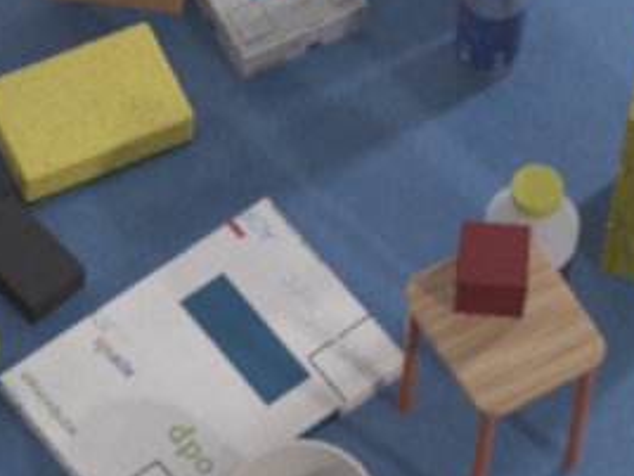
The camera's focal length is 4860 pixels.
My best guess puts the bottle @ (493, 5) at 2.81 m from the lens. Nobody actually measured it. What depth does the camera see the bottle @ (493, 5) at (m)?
3 m

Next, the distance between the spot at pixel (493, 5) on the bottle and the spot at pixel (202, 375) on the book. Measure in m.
0.29 m

